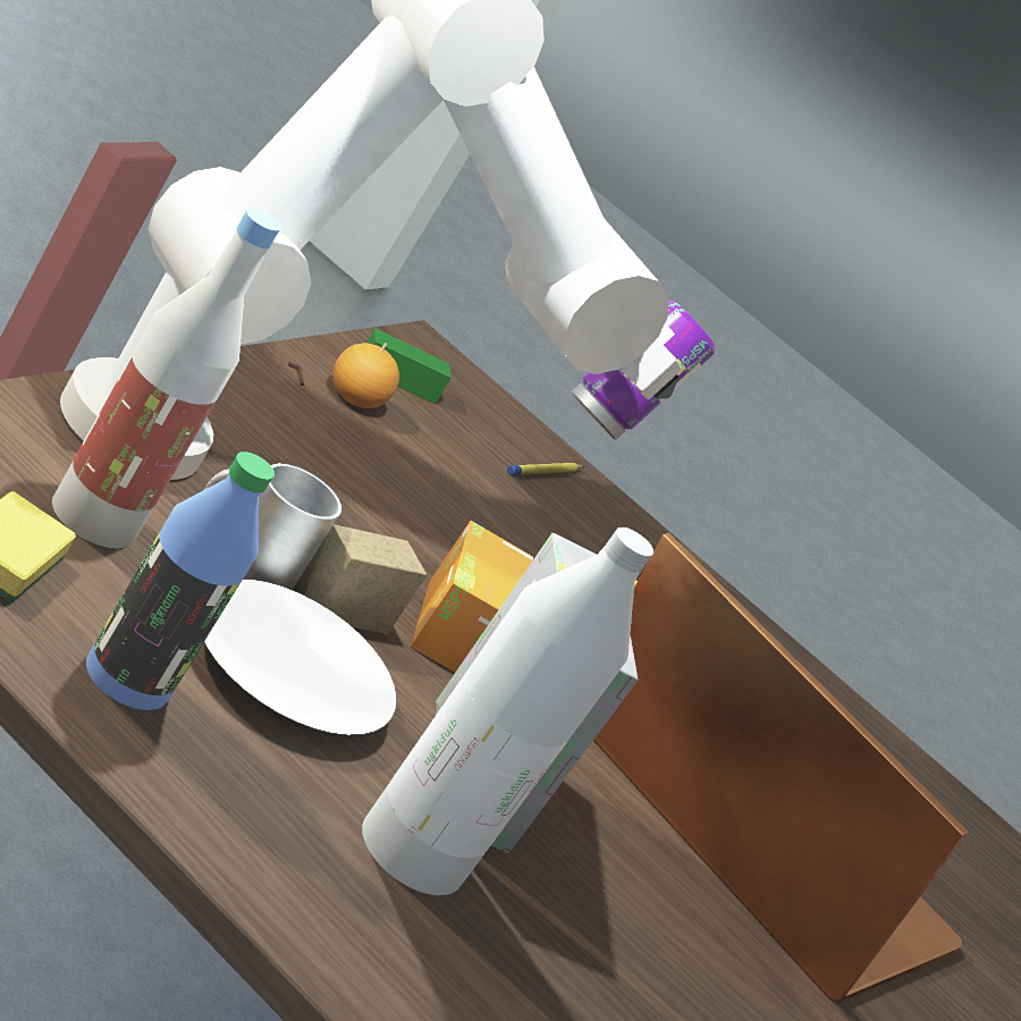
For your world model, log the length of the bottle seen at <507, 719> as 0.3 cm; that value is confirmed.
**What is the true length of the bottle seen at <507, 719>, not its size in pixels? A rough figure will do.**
That 0.3 cm doesn't fit this picture. I'd estimate 0.3 m.

